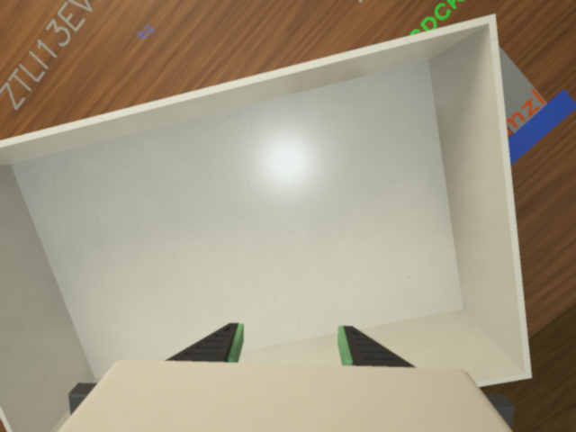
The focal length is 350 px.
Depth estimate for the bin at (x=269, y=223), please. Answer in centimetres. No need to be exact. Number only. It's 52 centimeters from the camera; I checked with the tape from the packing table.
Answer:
52
